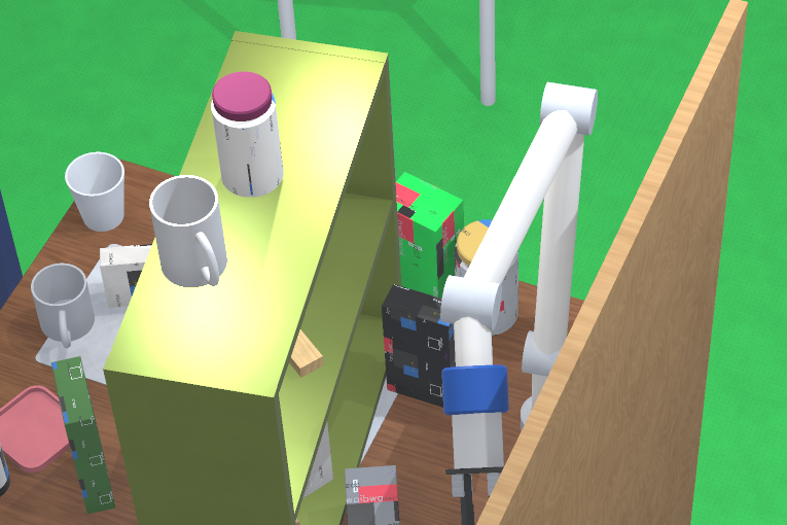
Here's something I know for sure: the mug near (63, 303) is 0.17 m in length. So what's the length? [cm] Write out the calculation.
Physical size: about 17.0 cm, as given
There's nothing to calculate: the length is 17.0 cm.
